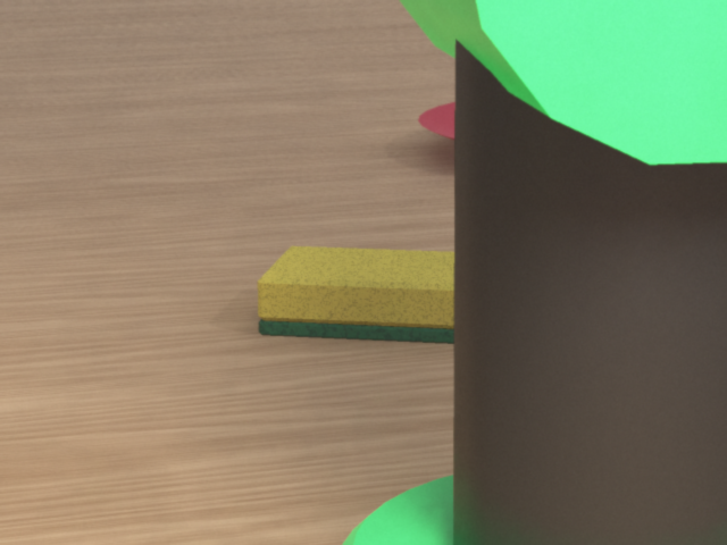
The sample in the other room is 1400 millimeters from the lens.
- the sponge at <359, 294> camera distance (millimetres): 744
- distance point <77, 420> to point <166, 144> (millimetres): 532
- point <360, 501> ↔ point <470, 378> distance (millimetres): 162
